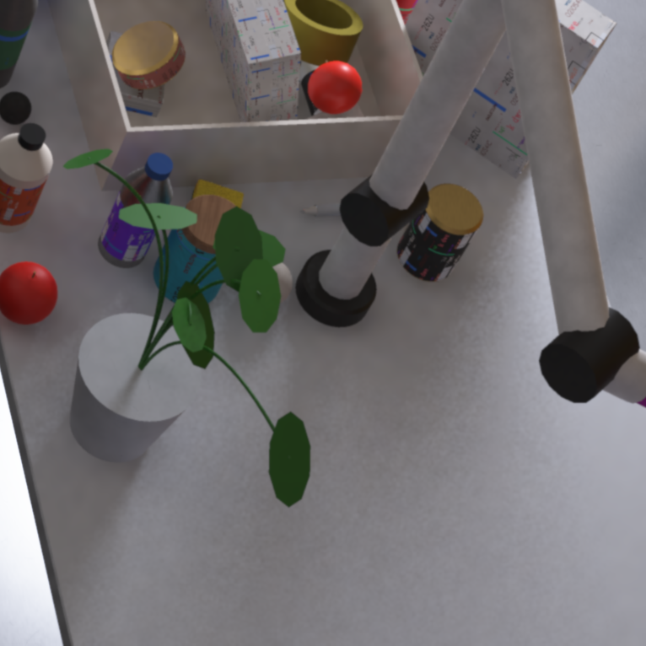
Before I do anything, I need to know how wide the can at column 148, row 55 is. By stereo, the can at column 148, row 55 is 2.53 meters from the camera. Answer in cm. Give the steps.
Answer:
Distance from the camera = 253.0 cm (as stated)
Edge pixels: (117, 70), (179, 39)
Size in the image = √((179 - 117)² + (70 - 39)²) = 69 px
Focal length ≈ 2920 px
Actual size = distance from the camera × size in the image / focal length = 253.0 × 69 / 2920 = 6.0 cm
